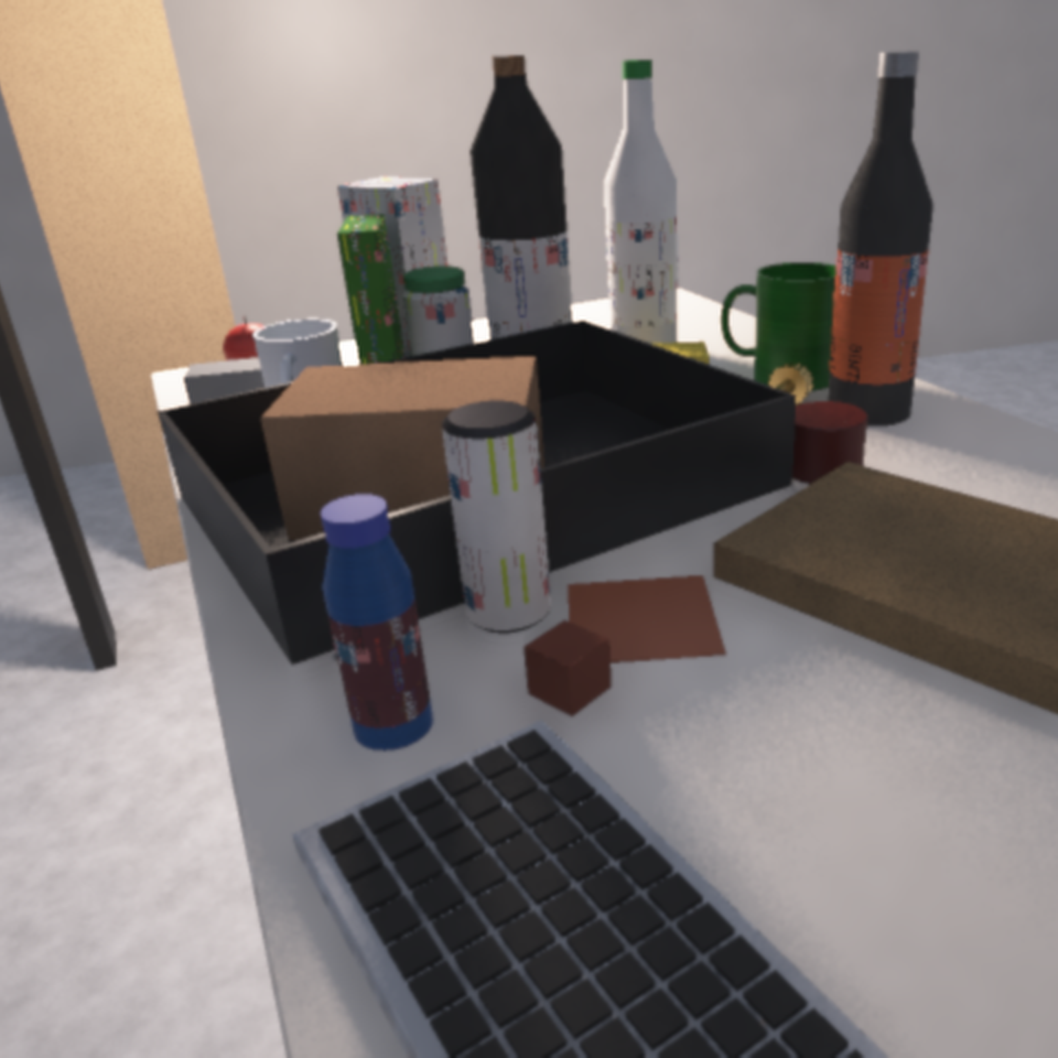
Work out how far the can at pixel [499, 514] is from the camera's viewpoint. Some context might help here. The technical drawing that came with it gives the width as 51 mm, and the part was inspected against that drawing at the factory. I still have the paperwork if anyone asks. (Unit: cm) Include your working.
Actual size = 5.1 cm (as stated)
Opposite edges: (455, 520), (543, 512)
Size in the image = sqrt((543 - 455)**2 + (520 - 512)**2) = 88 px
Focal length ~ 950 px
Distance from the camera = focal length * actual size / size in the image = 950 * 5.1 / 88 = 55.1 cm
